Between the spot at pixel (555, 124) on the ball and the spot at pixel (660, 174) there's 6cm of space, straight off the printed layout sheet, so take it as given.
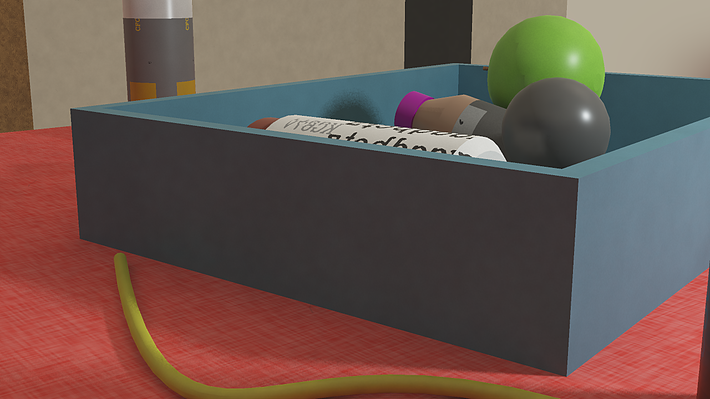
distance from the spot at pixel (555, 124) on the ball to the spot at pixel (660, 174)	6cm
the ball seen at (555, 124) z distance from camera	33.4cm
